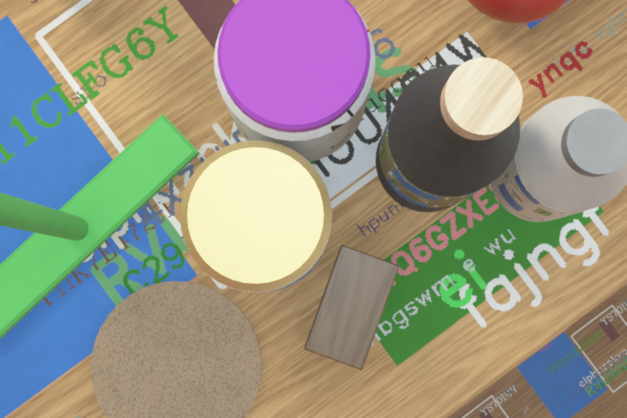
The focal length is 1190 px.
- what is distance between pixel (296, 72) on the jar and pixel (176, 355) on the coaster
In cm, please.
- 20 cm.
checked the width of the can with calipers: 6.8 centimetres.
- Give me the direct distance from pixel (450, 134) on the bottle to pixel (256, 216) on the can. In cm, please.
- 11.9 cm.
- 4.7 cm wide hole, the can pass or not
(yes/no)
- No.
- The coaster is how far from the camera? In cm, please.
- 63.1 cm.
